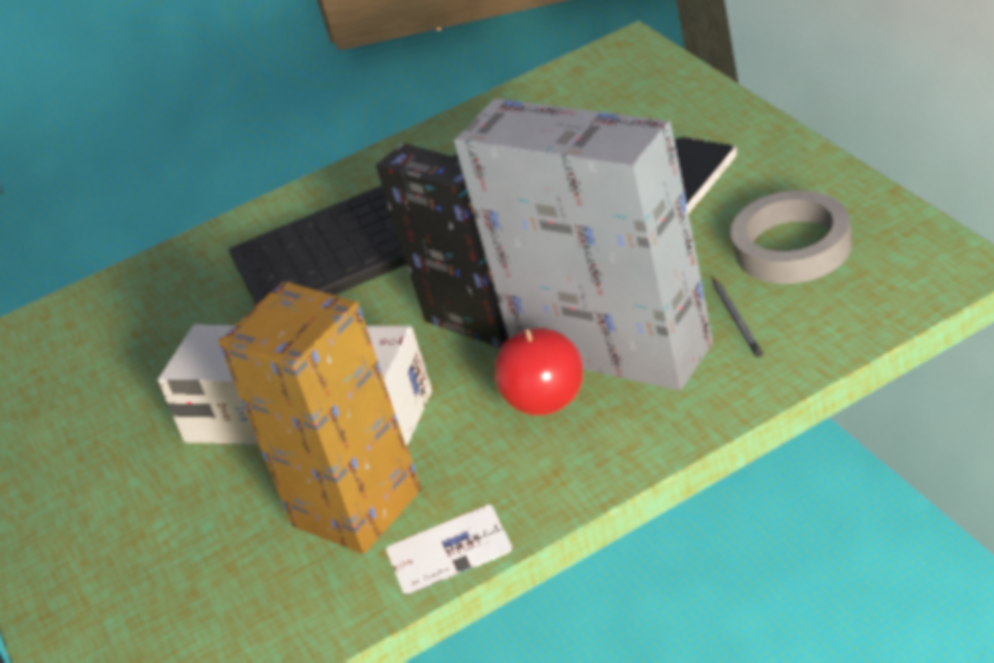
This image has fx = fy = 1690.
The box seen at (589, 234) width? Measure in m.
0.17 meters

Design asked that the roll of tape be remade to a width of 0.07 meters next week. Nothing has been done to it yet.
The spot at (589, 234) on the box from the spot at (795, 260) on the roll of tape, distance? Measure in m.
0.22 meters

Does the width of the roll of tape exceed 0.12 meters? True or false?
false

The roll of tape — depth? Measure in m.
1.44 meters

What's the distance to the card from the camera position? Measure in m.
1.27 meters

